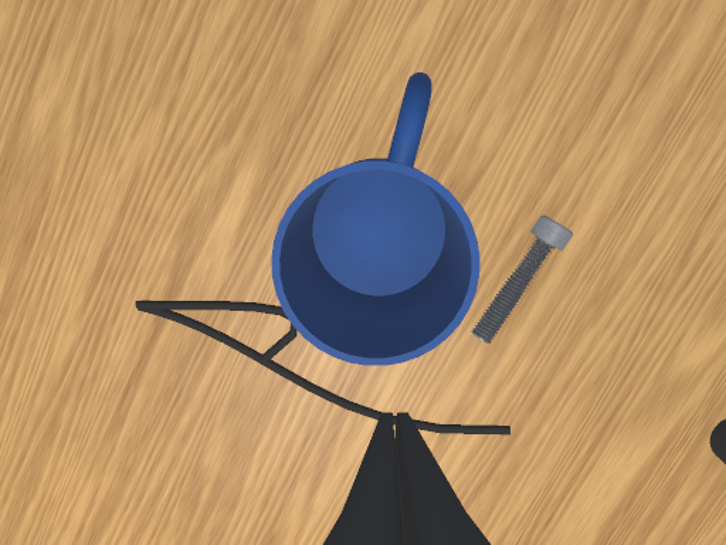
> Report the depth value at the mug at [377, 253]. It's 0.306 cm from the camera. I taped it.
It looks closer to 0.306 m, so I'd double-check that 0.306 cm.
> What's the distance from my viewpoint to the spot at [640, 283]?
0.308 m
